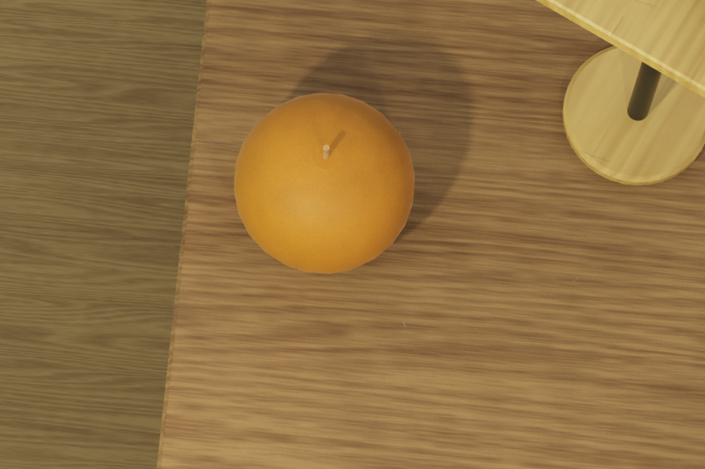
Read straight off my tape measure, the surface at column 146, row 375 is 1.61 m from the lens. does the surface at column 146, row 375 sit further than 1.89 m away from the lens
no

